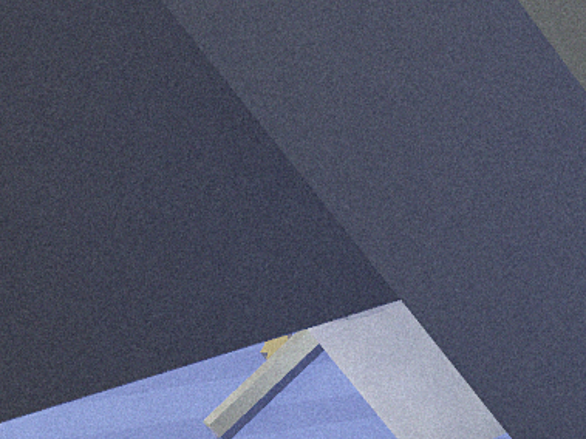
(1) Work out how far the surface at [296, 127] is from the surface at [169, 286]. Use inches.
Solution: I get 3.3 inches.
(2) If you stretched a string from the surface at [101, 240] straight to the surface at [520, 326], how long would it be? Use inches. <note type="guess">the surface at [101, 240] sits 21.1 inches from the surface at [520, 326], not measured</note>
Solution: Approximately 3.7 inches.
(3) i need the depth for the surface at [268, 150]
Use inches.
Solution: Estimated at 23.9 inches.
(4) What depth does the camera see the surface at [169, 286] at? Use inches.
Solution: It's 25.2 inches away.
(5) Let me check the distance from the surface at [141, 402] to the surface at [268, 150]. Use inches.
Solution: I'd say 10.8 inches.
